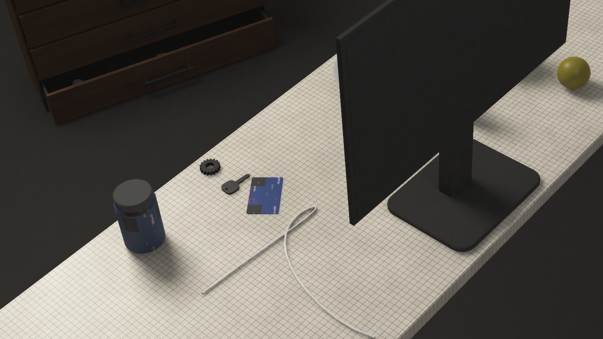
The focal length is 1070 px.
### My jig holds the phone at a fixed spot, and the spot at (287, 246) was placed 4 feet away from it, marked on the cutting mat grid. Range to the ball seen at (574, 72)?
4 feet

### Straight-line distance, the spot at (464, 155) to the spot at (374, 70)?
1 foot

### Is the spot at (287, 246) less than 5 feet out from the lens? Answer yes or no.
yes

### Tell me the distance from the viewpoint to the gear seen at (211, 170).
4 feet

